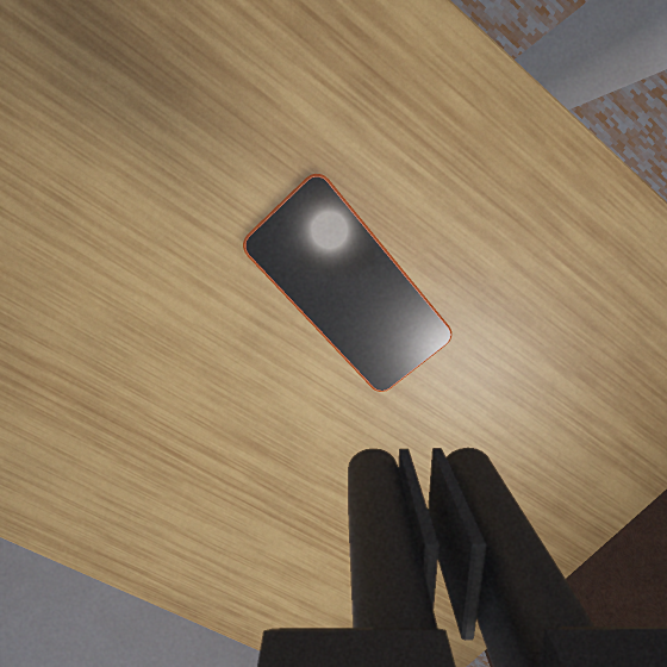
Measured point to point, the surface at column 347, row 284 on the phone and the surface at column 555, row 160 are 15 cm apart.
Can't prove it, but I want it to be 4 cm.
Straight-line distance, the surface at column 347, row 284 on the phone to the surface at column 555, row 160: 15 cm.
